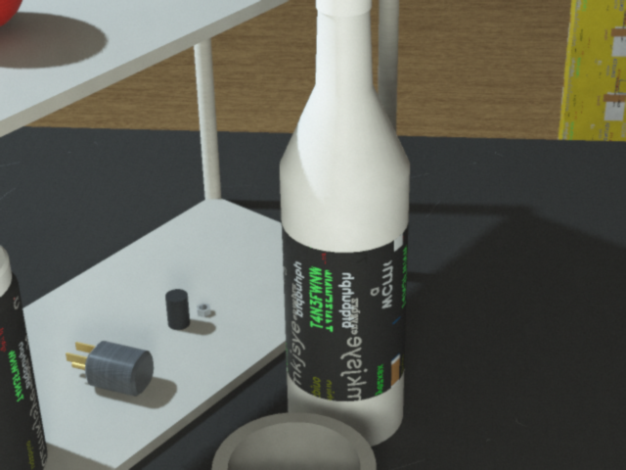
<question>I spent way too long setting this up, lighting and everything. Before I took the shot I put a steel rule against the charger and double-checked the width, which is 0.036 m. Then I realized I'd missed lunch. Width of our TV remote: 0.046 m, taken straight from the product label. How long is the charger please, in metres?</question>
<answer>0.07 m</answer>
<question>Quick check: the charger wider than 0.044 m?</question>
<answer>Nope</answer>
